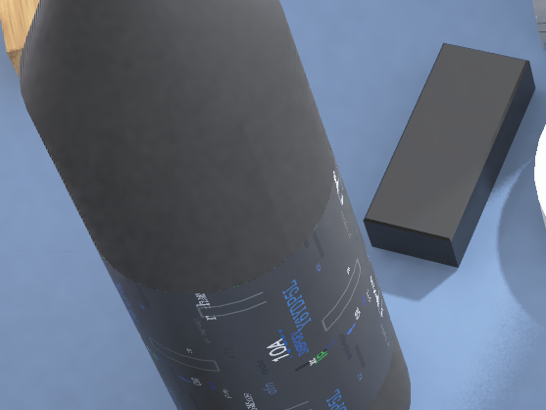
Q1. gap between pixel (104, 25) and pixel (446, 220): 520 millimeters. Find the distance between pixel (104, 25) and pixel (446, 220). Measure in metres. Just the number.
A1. 0.52

